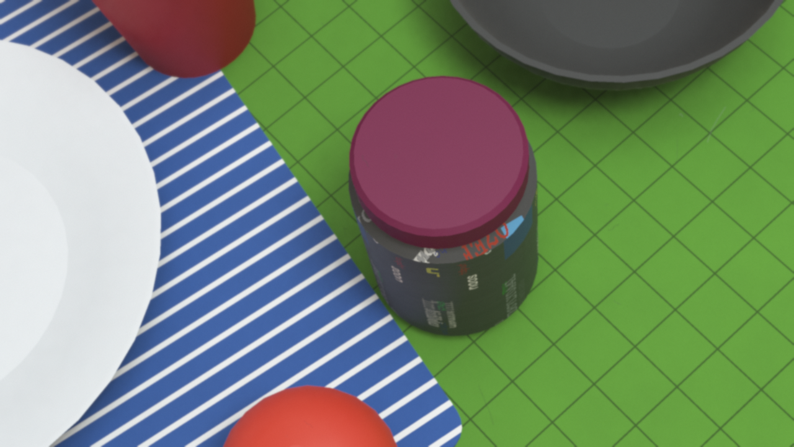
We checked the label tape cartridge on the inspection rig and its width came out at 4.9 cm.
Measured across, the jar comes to 6.8 cm.
